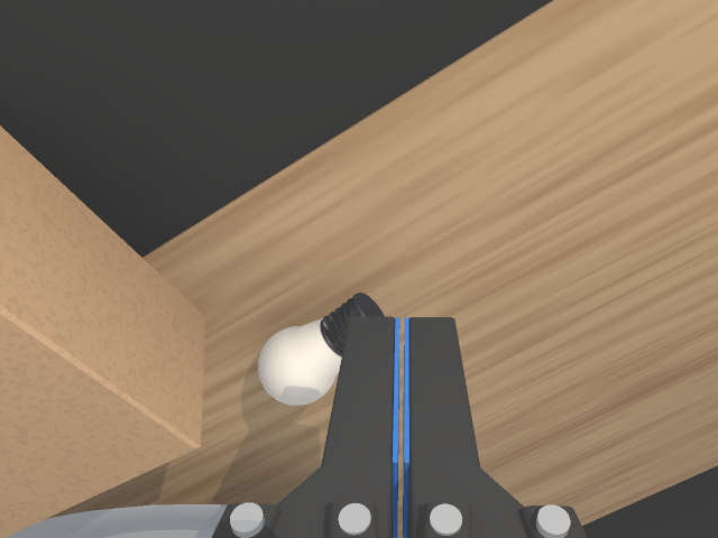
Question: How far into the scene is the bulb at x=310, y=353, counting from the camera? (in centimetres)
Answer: approximately 18 centimetres

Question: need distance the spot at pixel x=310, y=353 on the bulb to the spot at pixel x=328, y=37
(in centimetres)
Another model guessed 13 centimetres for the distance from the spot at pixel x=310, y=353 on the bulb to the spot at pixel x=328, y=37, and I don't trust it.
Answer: approximately 8 centimetres

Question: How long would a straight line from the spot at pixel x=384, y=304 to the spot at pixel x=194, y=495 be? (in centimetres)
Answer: approximately 11 centimetres

